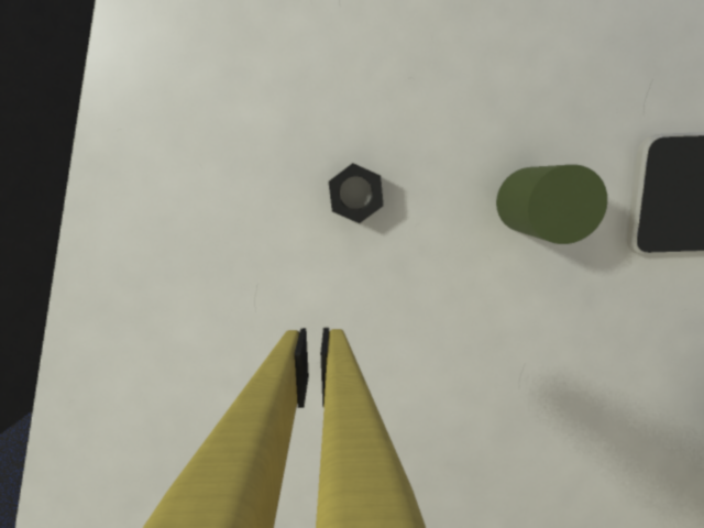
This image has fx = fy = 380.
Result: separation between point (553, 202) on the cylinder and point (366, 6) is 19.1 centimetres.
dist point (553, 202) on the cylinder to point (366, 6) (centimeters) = 19.1
